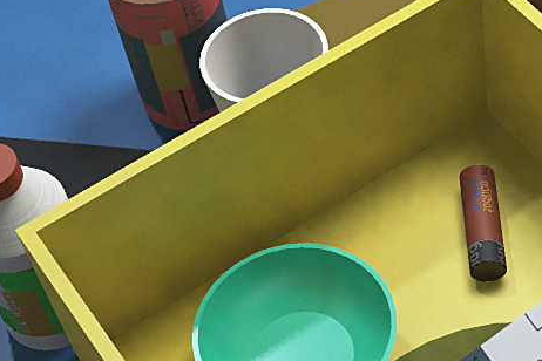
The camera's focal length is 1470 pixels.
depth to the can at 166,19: 34 inches
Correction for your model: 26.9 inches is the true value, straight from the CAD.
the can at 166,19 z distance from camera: 26.9 inches
